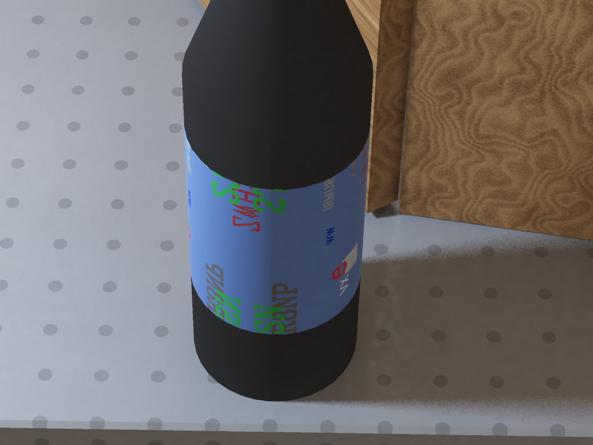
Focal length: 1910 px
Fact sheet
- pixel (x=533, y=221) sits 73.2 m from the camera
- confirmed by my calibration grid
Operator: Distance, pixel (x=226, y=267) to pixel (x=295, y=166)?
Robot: 6 cm
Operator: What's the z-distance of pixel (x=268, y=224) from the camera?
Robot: 61 cm
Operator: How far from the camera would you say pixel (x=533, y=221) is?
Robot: I think there's been a mix-up: it looks like 73.2 cm, not 73.2 m.
